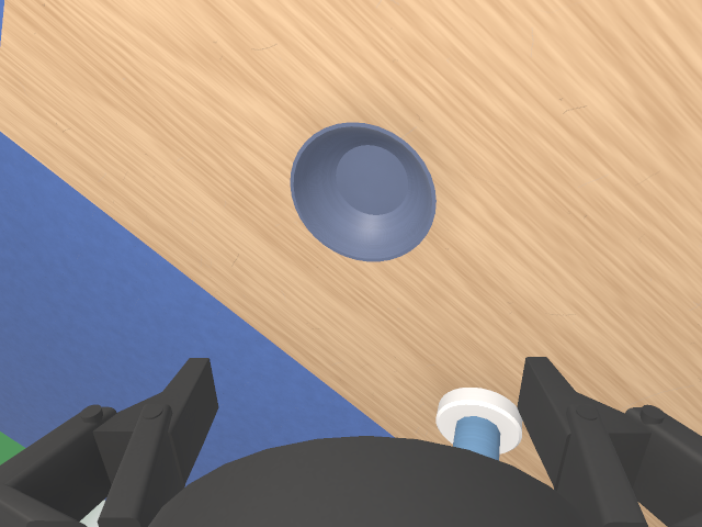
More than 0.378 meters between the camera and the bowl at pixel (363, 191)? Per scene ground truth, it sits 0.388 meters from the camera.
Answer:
yes
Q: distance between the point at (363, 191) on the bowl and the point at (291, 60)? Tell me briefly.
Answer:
0.12 meters
